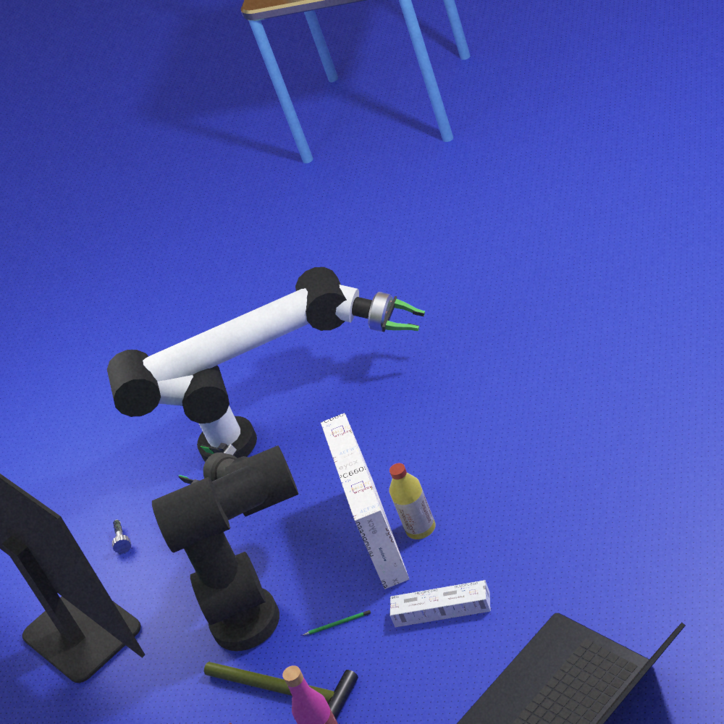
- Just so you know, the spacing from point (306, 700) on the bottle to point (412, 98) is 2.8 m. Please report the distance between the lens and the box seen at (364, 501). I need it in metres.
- approximately 3.92 m
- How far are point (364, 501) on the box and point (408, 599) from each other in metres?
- approximately 0.27 m
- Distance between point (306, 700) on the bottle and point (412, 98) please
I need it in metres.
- 2.8 m
